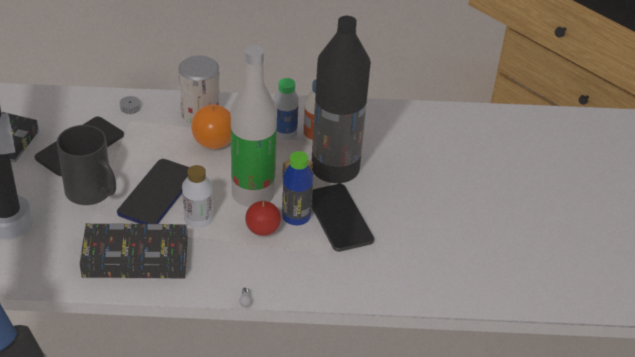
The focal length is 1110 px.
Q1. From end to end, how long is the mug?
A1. 0.14 m

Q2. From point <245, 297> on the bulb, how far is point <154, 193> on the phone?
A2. 0.3 m

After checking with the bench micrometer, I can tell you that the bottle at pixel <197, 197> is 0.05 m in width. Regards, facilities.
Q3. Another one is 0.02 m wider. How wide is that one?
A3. 0.07 m

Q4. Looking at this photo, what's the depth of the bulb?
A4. 1.81 m

